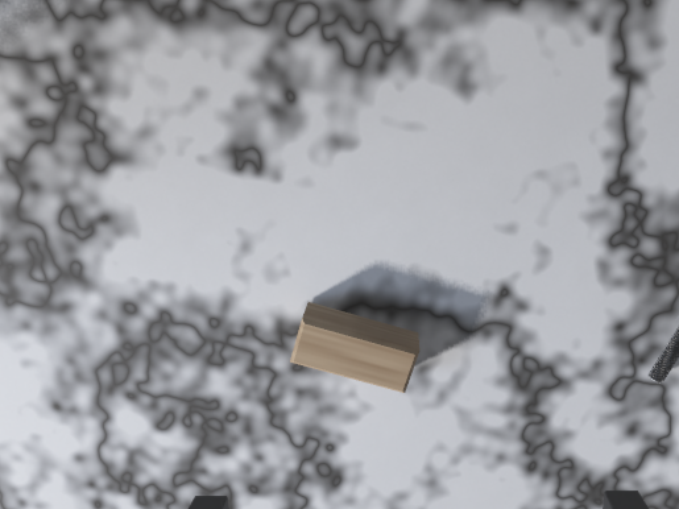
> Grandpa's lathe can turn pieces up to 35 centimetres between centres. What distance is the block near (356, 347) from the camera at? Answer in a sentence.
In camera coordinates, the block near (356, 347) has a depth of 21.3 centimetres.
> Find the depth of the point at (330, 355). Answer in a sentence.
The camera sees the point at (330, 355) at a depth of 21.5 centimetres.
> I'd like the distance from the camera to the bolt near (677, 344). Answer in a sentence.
The camera is separated from the bolt near (677, 344) by 21.4 centimetres.
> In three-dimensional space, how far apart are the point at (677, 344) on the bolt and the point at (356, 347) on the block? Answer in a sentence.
Taking depth into account, the point at (677, 344) on the bolt and the point at (356, 347) on the block are 11.3 centimetres apart.
